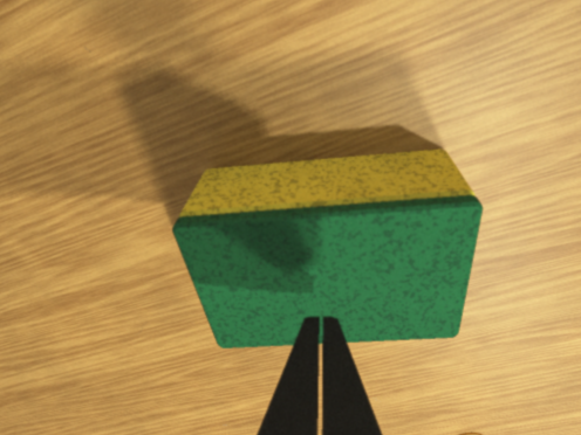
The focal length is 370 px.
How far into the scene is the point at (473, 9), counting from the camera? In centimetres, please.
11.3 cm
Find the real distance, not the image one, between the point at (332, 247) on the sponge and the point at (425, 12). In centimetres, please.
7.8 cm
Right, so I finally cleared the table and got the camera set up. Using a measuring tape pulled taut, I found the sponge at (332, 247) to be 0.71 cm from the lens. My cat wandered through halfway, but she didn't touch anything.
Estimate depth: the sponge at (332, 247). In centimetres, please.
That 0.71 cm doesn't fit this picture. I'd estimate 11.6 cm.
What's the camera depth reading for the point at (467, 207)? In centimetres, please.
10.5 cm
